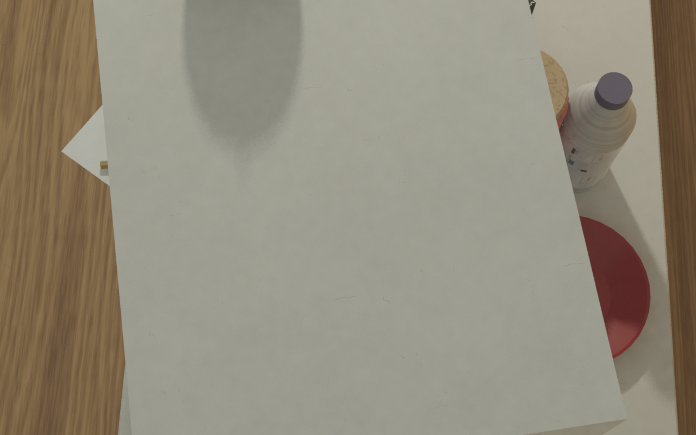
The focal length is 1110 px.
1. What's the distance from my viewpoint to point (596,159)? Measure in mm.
1013 mm.
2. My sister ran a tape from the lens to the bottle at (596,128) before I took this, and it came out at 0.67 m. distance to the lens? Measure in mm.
670 mm.
